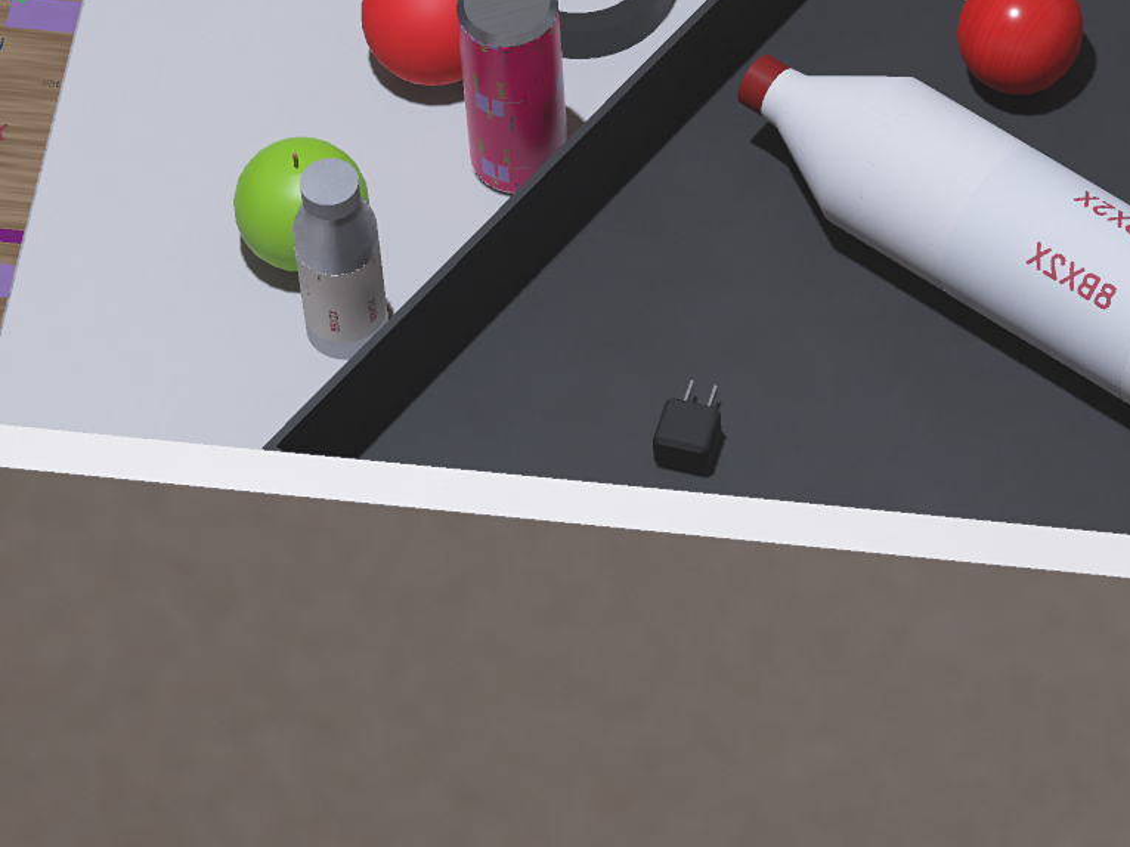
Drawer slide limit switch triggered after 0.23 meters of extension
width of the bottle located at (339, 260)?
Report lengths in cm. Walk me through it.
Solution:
Depth ≈ 300.0 cm
Endpoints: (298, 263), (380, 253)
Size in the image = sqrt((380 - 298)^2 + (263 - 253)^2) = 83 px
Focal length ≈ 5820 px
Physical size = depth * size in the image / focal length = 300.0 * 83 / 5820 = 4.3 cm
